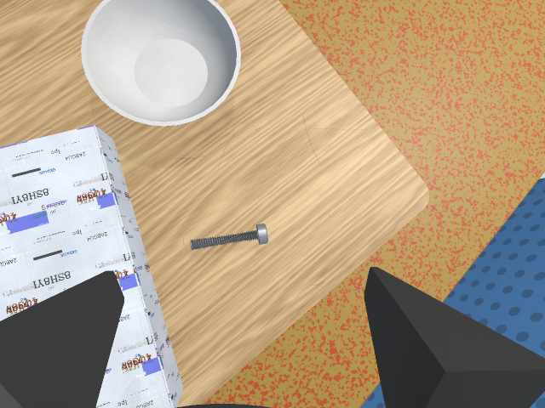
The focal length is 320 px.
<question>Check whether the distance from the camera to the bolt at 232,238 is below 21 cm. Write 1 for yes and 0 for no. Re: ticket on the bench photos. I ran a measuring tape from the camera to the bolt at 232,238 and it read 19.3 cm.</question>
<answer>1</answer>
